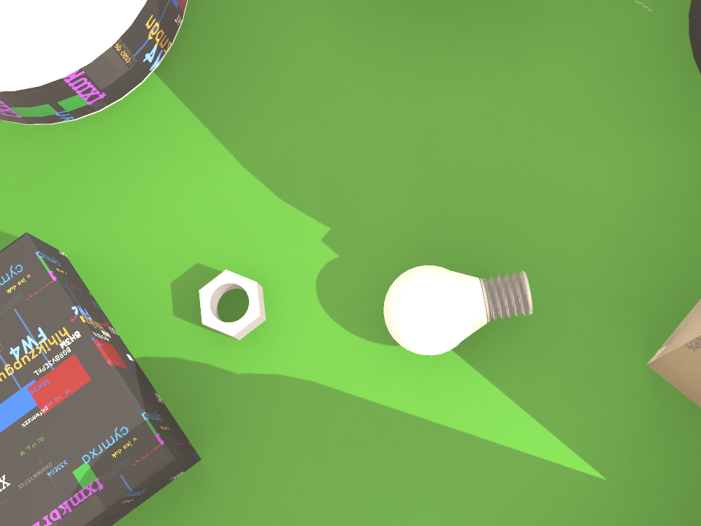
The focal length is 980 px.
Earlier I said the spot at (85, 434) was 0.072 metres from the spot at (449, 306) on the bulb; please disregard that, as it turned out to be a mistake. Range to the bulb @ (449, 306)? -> 0.246 metres
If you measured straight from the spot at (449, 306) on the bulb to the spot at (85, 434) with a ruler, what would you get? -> 0.096 metres
